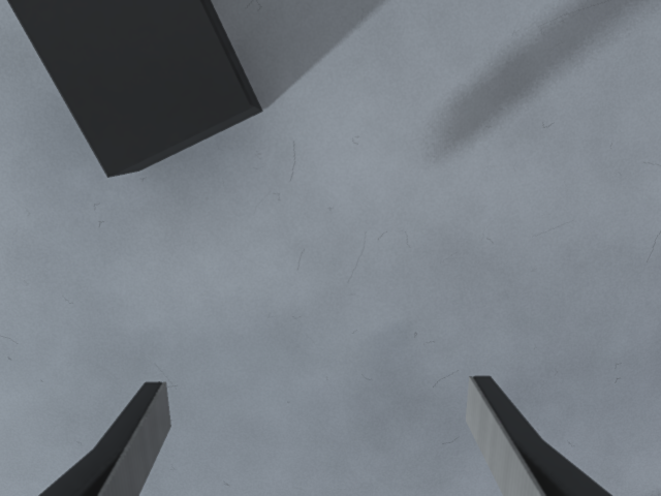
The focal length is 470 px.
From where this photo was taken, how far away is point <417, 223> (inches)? 6.4 in
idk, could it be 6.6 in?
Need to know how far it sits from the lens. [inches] 6.4 in
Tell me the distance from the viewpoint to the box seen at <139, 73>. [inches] 4.8 in
